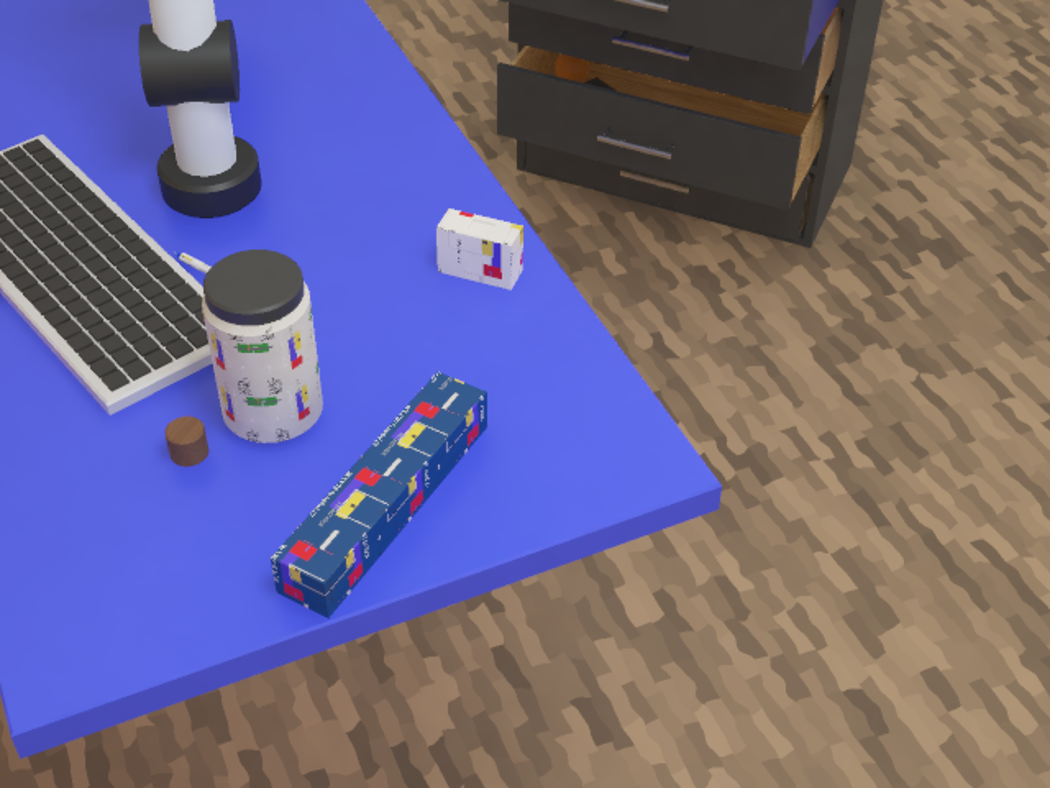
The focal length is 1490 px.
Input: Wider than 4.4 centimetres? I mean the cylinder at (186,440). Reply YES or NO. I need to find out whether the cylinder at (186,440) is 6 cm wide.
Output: NO
